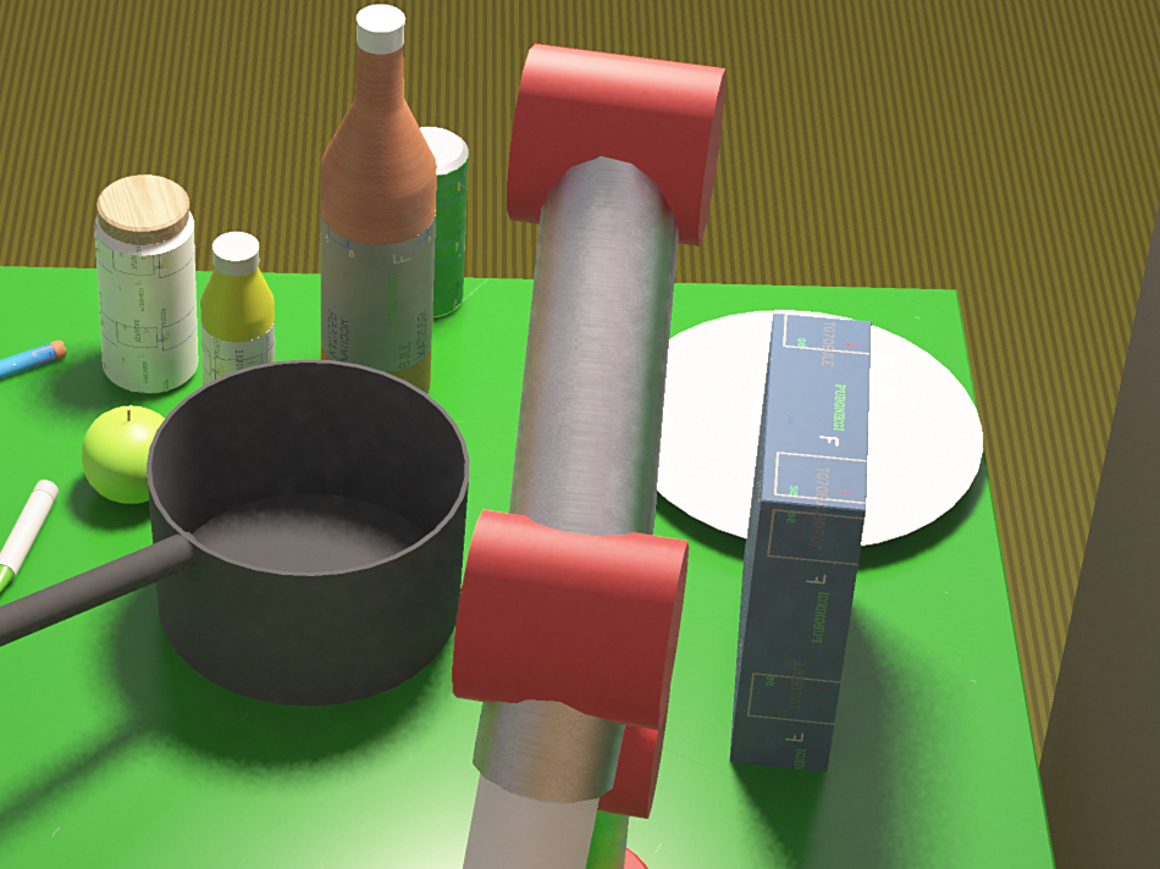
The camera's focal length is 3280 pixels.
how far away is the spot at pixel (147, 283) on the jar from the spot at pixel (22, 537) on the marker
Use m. ~0.19 metres
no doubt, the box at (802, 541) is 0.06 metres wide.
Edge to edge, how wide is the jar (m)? ~0.06 metres
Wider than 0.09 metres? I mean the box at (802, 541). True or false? false
